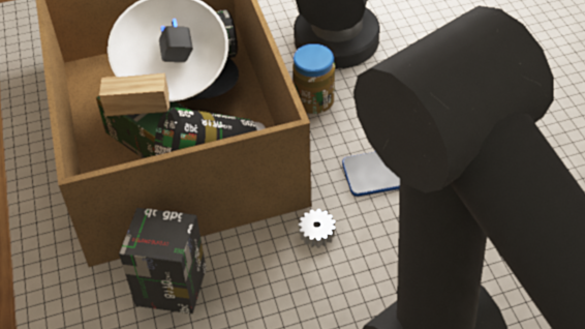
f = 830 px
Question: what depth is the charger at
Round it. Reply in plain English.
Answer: The charger sits 45 in from the camera.

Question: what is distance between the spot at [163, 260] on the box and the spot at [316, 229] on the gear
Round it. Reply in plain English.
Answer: The vector from the spot at [163, 260] on the box to the spot at [316, 229] on the gear has a length of 9 in.

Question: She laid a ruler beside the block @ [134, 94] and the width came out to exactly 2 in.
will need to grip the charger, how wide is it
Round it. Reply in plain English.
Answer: The charger has a width of 2 in.

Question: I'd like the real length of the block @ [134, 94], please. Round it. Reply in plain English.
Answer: The true length of the block @ [134, 94], not its pixel size, is 4 in.

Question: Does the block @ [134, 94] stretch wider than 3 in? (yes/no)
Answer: no

